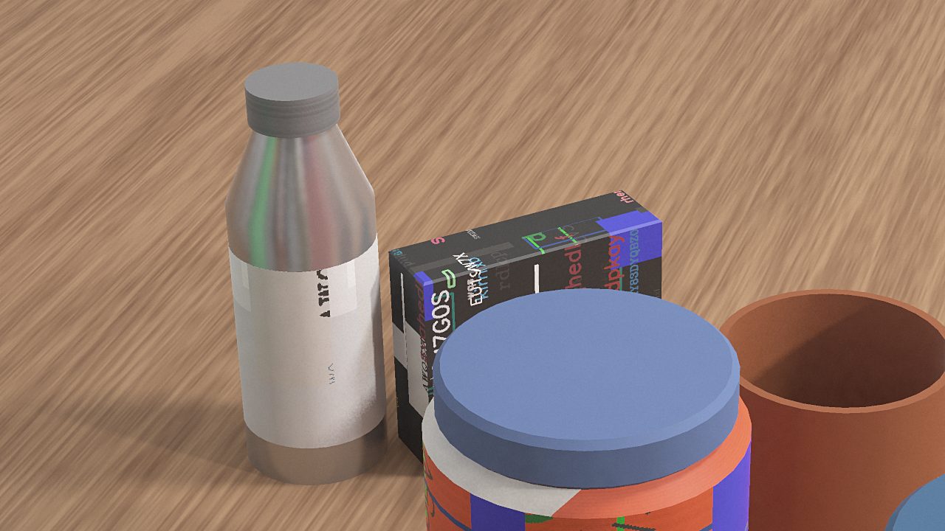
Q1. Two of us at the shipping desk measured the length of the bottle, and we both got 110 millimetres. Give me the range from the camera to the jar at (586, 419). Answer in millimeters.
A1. 447 millimetres

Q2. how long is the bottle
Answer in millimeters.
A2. 110 millimetres

